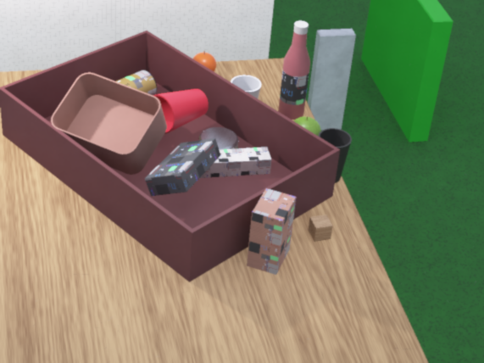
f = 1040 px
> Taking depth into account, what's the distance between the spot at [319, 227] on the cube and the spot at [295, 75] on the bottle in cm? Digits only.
43
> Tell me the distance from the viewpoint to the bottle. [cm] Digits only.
231
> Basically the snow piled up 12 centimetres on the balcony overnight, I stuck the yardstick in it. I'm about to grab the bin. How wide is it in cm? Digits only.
21
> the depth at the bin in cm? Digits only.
216
